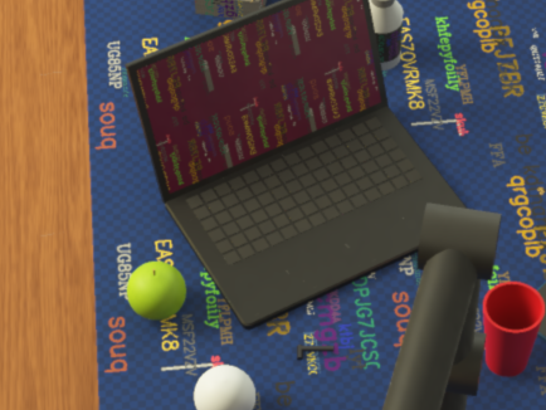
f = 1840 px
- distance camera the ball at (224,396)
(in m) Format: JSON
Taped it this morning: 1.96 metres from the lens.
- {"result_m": 1.96}
